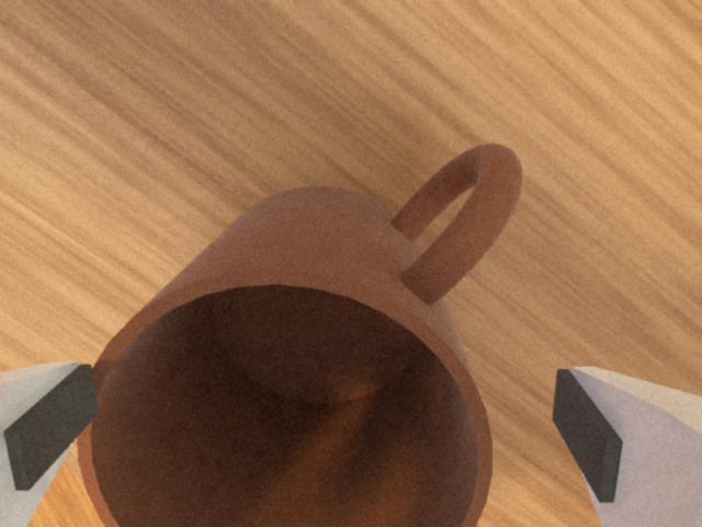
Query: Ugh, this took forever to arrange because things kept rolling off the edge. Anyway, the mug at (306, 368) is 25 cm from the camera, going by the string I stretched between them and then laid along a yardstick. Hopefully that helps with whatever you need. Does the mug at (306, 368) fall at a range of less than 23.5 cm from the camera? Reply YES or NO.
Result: NO.
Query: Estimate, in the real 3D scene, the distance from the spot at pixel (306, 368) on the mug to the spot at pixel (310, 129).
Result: 10.7 cm.
